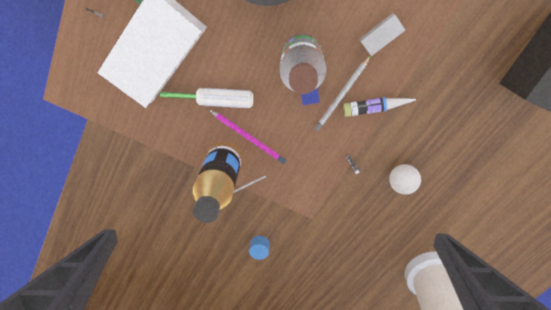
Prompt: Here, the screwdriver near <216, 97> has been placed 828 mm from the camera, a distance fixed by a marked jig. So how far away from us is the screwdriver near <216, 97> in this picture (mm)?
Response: 828 mm

